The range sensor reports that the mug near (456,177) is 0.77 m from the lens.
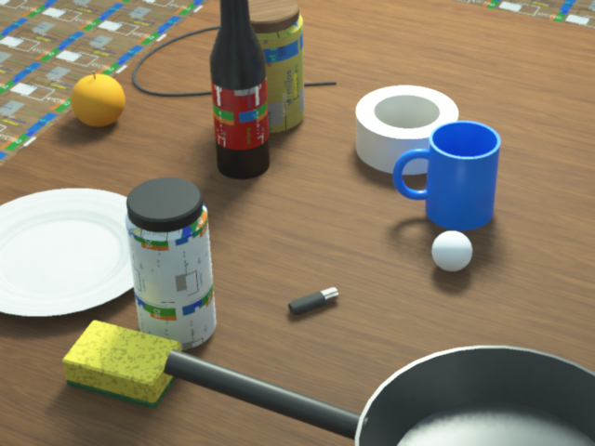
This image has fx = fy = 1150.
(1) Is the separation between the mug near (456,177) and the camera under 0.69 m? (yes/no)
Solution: no
